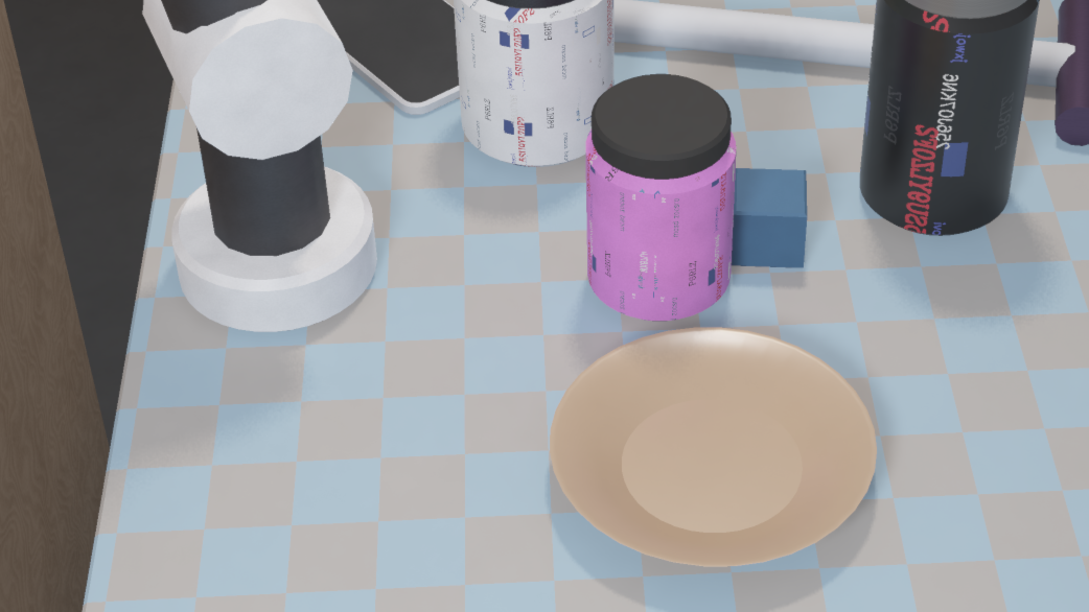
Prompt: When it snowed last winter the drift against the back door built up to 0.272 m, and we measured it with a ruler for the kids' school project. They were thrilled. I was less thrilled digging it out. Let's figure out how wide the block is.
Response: approx. 0.036 m

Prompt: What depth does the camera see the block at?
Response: approx. 1.048 m

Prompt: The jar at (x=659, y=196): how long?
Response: approx. 0.121 m

